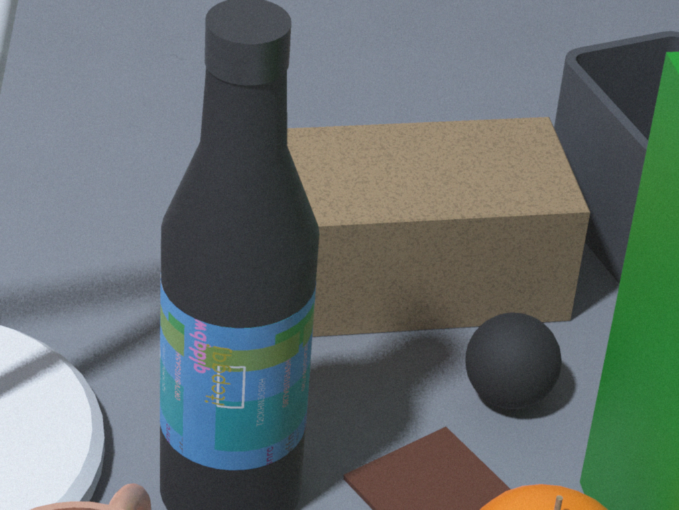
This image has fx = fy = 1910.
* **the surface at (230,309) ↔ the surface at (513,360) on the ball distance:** 169 mm
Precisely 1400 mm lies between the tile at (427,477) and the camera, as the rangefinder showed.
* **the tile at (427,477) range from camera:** 1400 mm
